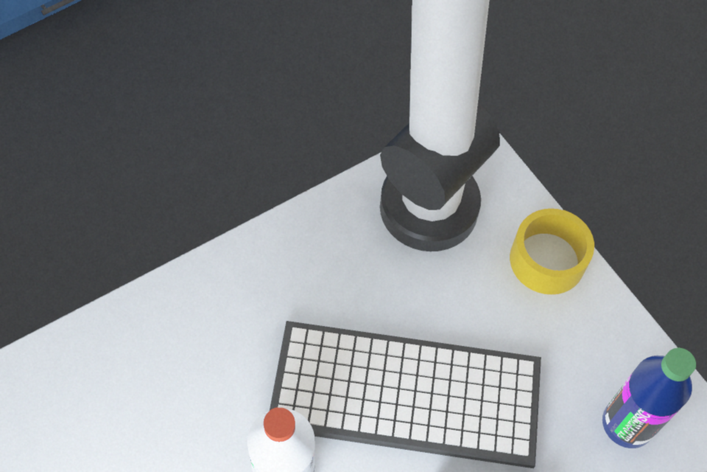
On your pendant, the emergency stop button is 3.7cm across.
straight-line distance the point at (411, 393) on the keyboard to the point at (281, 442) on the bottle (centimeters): 22.7
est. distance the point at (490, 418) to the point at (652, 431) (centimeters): 17.5
